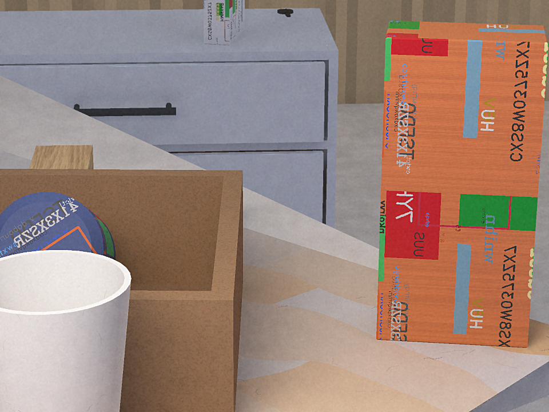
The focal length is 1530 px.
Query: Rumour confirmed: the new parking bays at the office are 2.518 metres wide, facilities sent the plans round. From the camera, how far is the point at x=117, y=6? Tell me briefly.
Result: Maybe 4.17 metres.
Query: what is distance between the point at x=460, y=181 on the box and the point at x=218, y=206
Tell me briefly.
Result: roughly 0.166 metres
